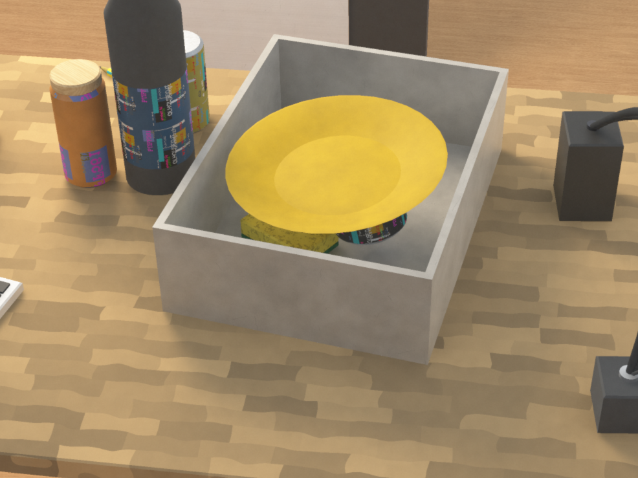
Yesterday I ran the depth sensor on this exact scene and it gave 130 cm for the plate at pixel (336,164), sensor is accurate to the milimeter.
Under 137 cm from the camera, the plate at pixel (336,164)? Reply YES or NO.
YES.
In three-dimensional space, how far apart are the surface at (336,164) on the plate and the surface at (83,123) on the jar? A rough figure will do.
About 26 cm.
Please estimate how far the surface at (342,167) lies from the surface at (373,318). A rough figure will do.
About 18 cm.
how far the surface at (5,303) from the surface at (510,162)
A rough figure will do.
About 55 cm.
